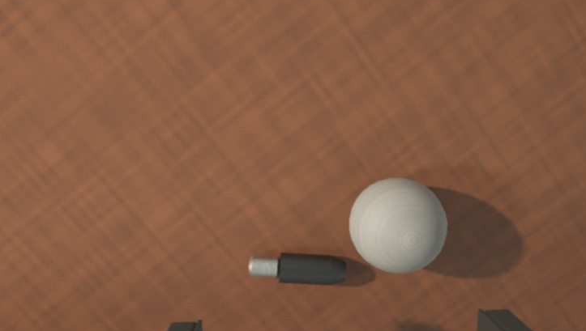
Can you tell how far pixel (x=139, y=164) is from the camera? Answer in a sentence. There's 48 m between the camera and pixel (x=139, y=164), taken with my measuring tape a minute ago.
48 m can't be right. It looks like about 0.186 m.
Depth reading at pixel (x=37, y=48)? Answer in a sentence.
It's 0.176 m away.
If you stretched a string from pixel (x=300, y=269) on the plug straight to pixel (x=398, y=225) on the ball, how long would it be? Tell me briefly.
Looks like 0.051 m.
